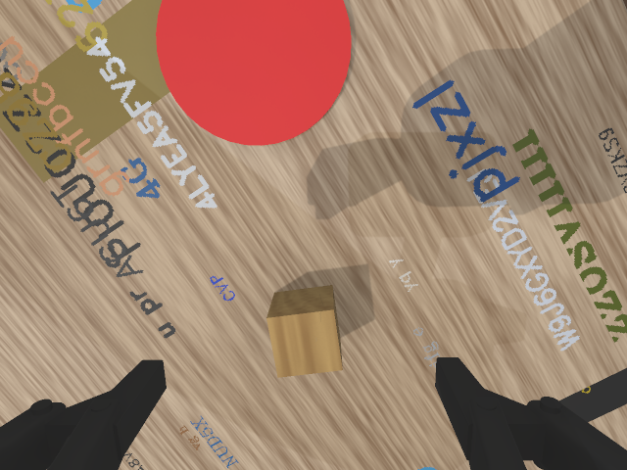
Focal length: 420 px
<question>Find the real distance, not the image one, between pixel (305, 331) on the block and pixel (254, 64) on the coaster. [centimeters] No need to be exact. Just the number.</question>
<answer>12</answer>
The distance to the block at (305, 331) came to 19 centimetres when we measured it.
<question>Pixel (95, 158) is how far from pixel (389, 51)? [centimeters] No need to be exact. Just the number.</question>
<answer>15</answer>
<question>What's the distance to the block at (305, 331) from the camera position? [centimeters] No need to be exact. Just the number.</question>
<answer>19</answer>
